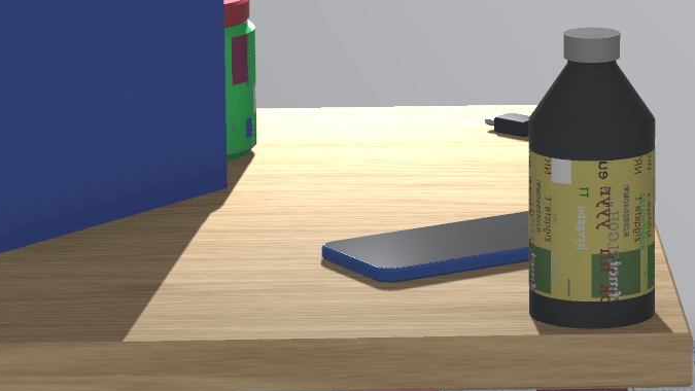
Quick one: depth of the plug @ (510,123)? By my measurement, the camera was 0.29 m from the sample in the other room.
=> 3.01 m
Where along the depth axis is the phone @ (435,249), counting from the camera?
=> 2.7 m
